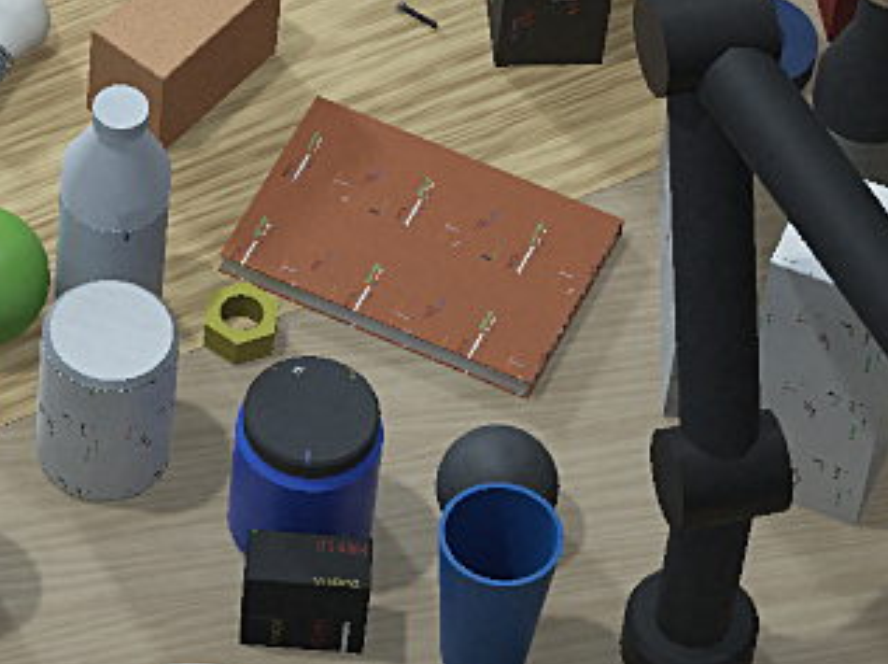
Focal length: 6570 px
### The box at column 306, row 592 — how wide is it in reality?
About 0.2 feet.

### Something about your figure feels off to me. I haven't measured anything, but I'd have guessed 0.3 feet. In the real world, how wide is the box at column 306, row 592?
About 0.2 feet.

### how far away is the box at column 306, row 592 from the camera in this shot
About 11.4 feet.

